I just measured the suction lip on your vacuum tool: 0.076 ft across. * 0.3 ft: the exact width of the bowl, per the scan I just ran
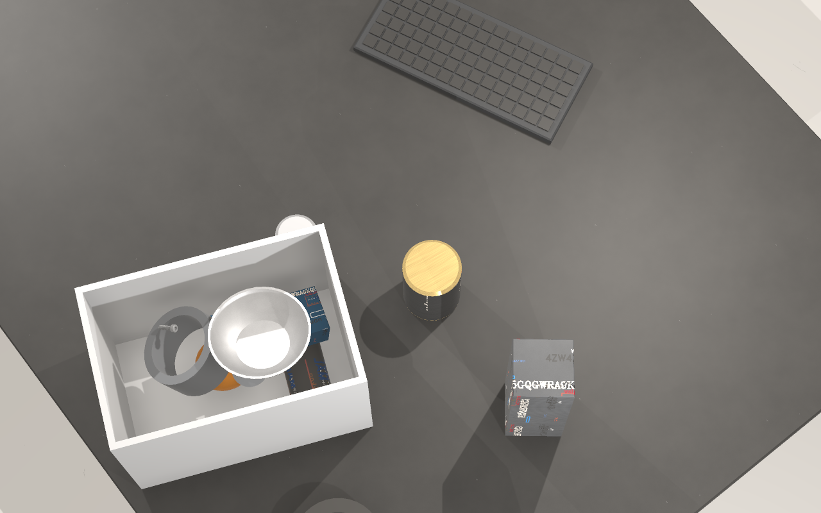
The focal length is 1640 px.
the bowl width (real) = 0.3 ft.
